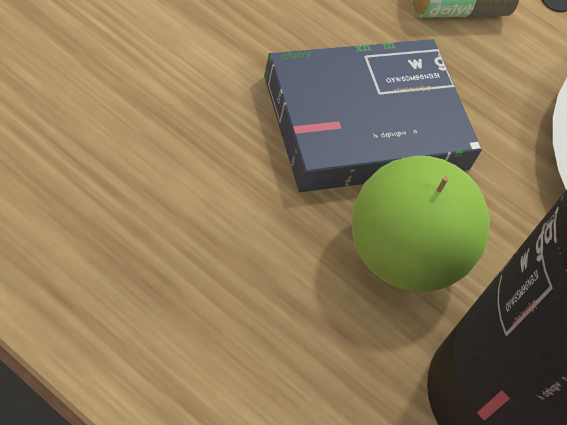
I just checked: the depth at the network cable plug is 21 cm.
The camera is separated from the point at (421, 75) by 49 cm.
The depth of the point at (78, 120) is 47 cm.
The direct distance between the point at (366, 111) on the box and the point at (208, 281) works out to 13 cm.
